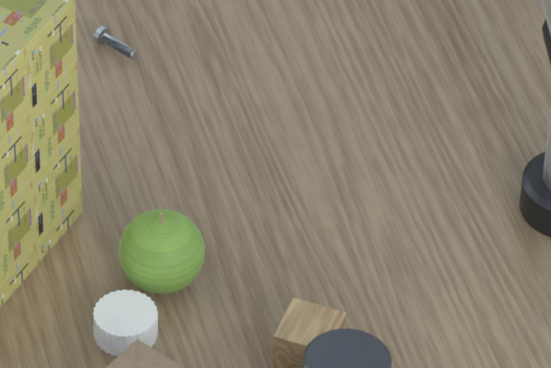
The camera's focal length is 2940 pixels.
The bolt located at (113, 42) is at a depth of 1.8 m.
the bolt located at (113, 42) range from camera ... 1.8 m.
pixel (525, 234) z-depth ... 1.7 m.
